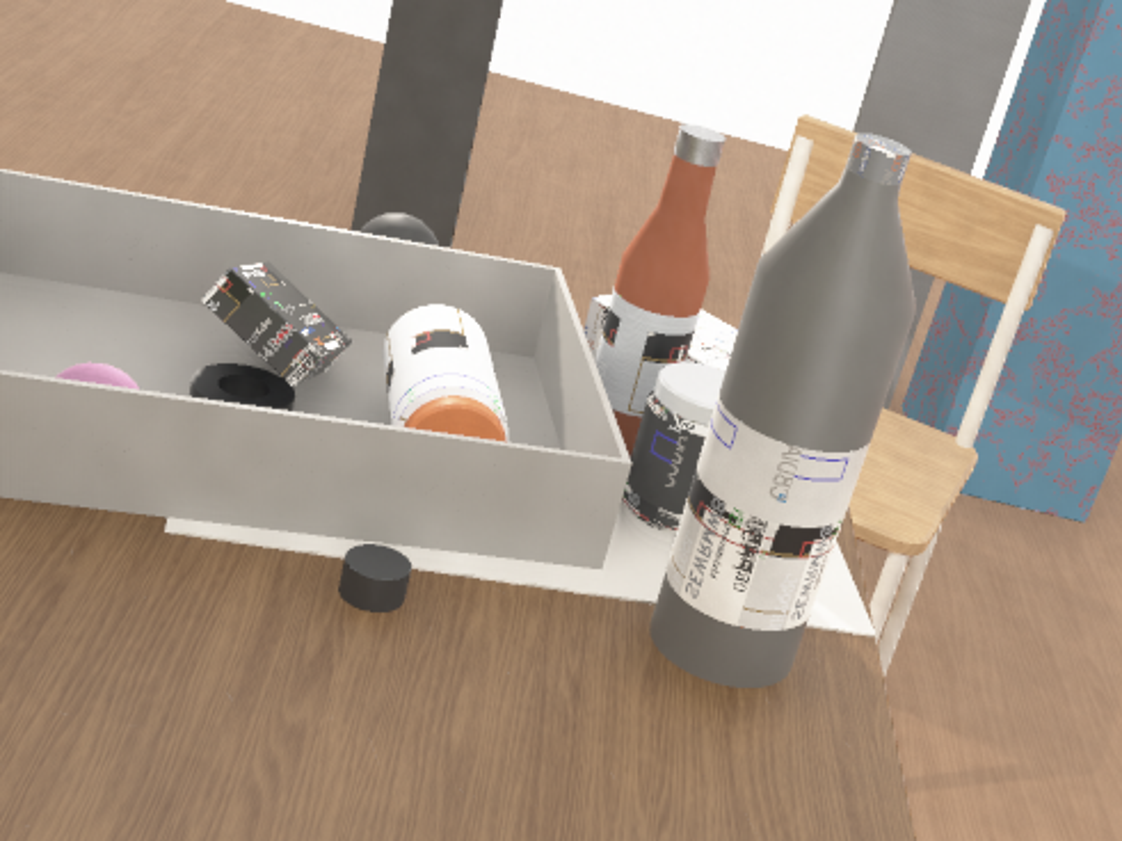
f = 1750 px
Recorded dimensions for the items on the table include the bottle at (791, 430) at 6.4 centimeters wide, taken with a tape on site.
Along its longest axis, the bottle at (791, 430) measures 23.7 centimeters.
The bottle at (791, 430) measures 6.4 centimeters across.
